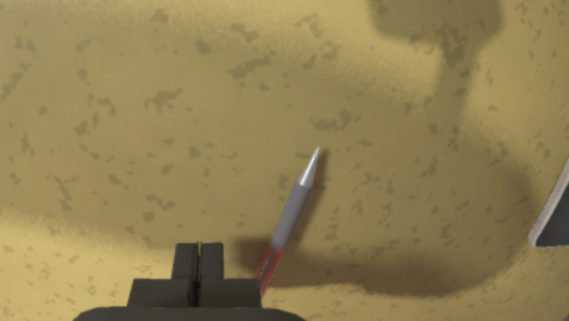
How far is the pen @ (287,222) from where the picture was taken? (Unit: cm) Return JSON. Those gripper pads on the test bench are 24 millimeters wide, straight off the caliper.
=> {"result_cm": 14.2}
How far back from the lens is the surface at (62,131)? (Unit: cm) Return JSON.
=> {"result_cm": 11.3}
